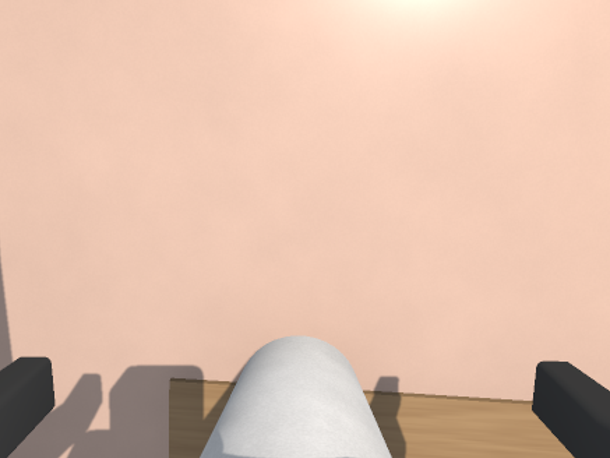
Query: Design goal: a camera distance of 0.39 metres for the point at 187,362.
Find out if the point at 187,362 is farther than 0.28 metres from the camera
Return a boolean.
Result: false
